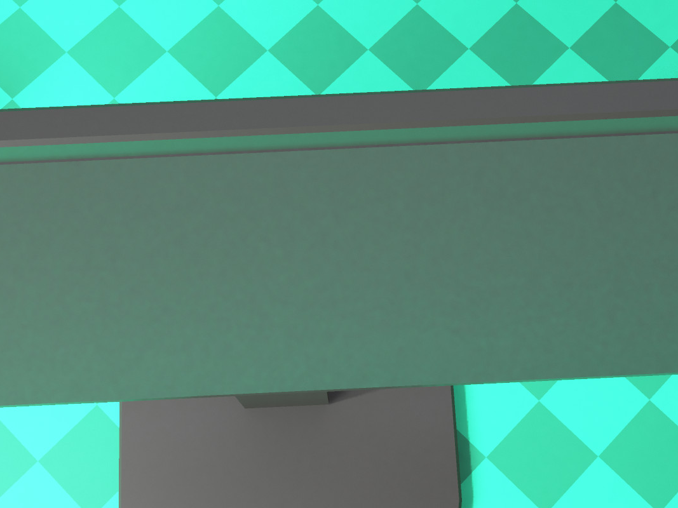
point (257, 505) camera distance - 66.4 centimeters
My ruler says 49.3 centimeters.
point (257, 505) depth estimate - 49.3 centimeters
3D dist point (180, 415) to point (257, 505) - 5.7 centimeters
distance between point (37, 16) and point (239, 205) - 43.6 centimeters
